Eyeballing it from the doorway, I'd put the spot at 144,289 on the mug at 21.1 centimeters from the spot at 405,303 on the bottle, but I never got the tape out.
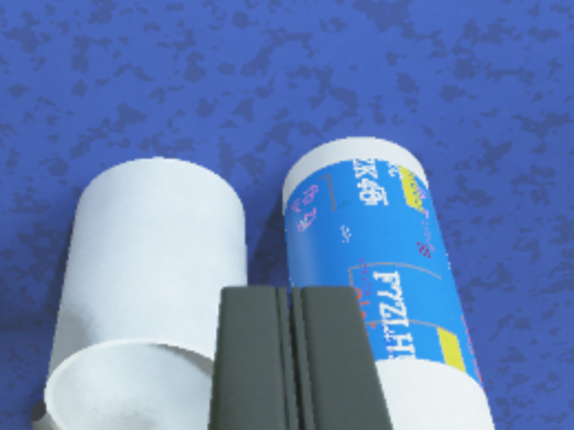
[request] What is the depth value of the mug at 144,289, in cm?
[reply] Maybe 36.6 centimeters.
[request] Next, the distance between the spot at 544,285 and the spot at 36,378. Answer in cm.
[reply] Around 29.1 centimeters, point to point.
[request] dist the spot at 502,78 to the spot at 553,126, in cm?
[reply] Around 3.9 centimeters.
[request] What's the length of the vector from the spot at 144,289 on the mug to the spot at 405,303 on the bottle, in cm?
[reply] roughly 10.2 centimeters
